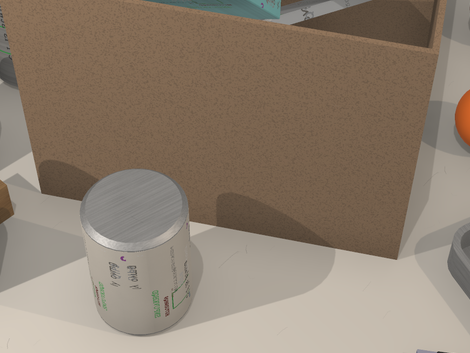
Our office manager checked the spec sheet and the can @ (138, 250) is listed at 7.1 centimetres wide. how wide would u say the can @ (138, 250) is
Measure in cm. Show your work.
True size ≈ 7.1 cm, as given
So the width is 7.1 cm.
